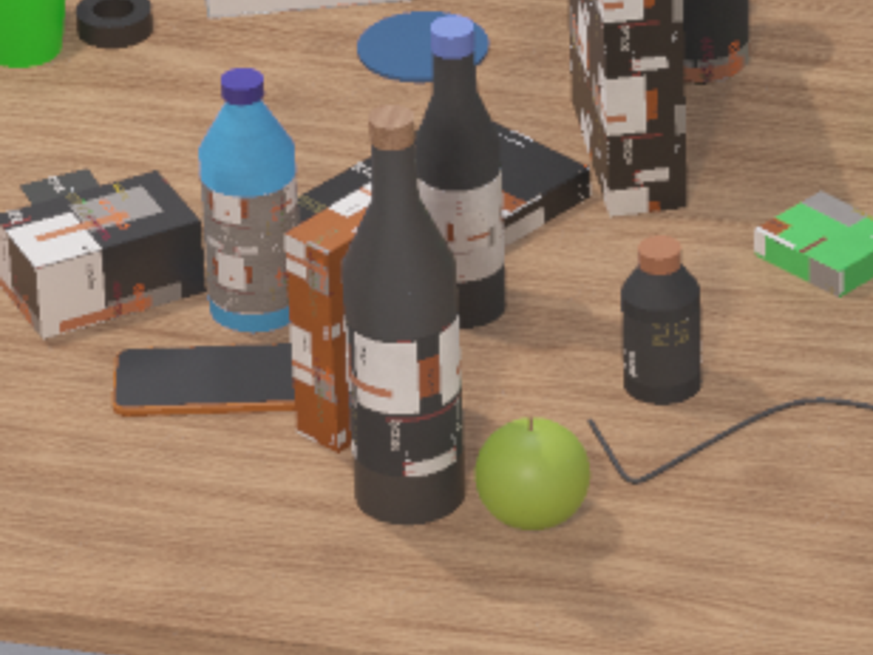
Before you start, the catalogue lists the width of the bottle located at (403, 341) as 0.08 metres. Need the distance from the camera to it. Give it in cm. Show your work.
Real span ≈ 8.0 cm, as given
Endpoints: (344, 317), (457, 312)
Span in the image = √((457 - 344)² + (317 - 312)²) = 113 px
Focal length ≈ 6380 px
Distance = focal length · real span / span in the image = 6380 · 8.0 / 113 = 451.7 cm
